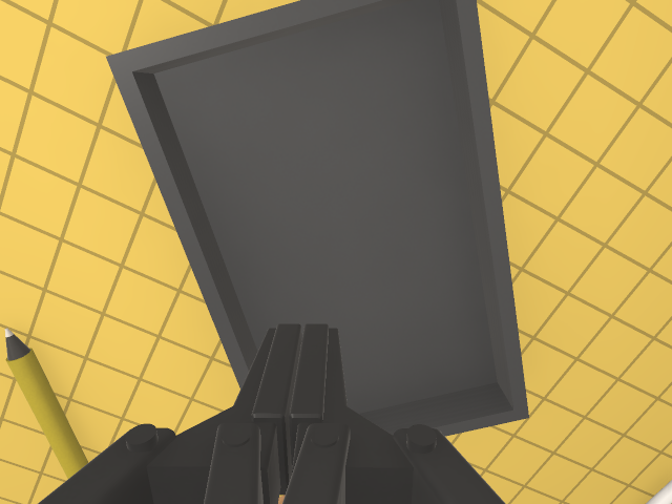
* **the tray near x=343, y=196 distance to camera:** 138 mm
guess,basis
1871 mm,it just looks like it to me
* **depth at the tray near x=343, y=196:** 138 mm
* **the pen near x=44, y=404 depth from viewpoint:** 157 mm
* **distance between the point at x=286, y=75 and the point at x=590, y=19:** 88 mm
